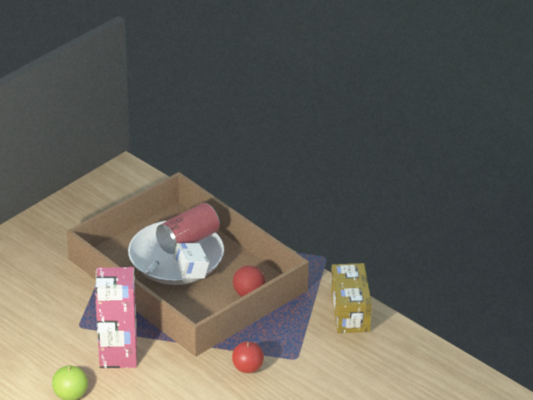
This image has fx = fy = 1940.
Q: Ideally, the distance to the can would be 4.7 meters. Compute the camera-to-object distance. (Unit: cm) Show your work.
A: Real size ≈ 13.4 cm
Opposite edges: (158, 243), (217, 213)
Size in the image = √((217 - 158)² + (243 - 213)²) = 66 px
Distance = focal length · real size / size in the image = 1940 · 13.4 / 66 = 393.9 cm
